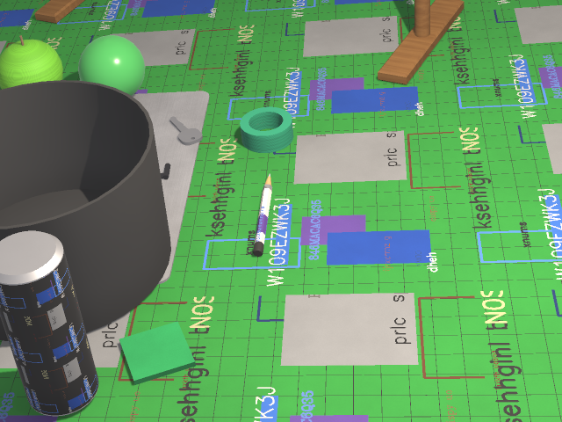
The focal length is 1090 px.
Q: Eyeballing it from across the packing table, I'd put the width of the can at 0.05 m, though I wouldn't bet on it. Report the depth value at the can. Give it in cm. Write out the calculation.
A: True size ≈ 5.2 cm
Opposite edges: (6, 335), (80, 311)
Size in the image = √((80 - 6)² + (335 - 311)²) = 78 px
Distance from the camera = focal length · true size / size in the image = 1090 · 5.2 / 78 = 72.7 cm
